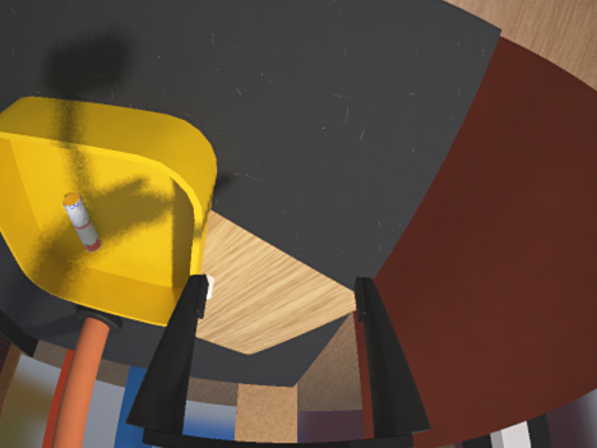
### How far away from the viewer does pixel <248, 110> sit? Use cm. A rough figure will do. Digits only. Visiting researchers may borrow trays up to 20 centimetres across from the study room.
21

